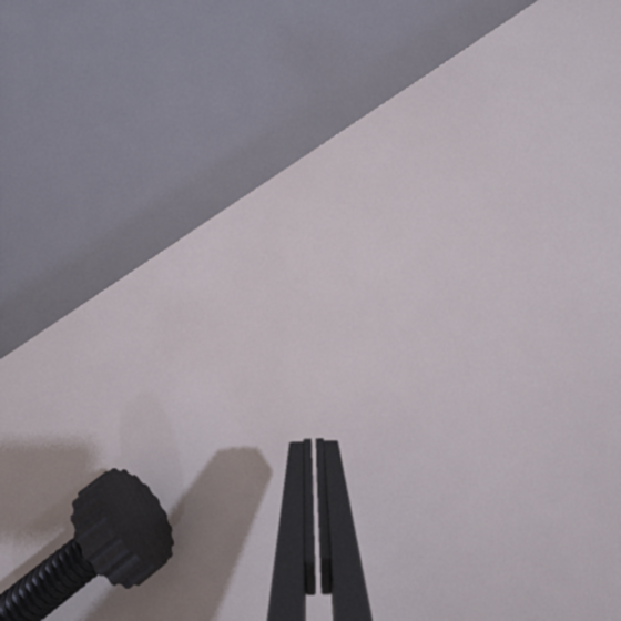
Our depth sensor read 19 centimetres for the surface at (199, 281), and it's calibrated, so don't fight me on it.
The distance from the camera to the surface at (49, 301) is 60 centimetres.
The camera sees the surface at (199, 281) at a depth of 19 centimetres.
